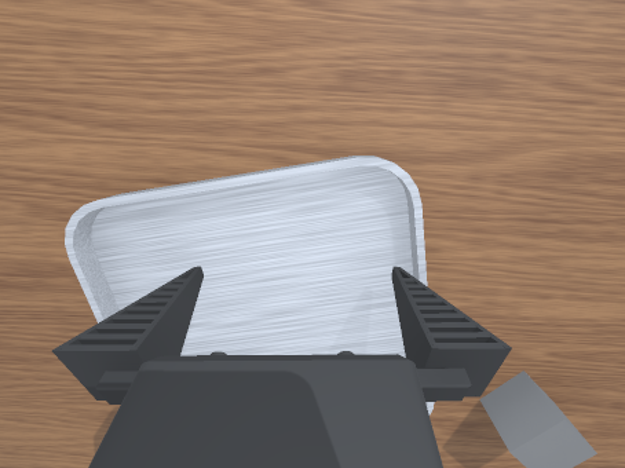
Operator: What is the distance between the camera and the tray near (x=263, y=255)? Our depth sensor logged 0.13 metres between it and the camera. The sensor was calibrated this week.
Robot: 0.13 metres from the camera.
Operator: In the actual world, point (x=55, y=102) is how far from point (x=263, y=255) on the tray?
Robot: It comes to 0.099 metres.
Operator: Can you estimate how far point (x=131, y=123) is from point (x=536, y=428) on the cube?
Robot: Straight line: 0.211 metres.
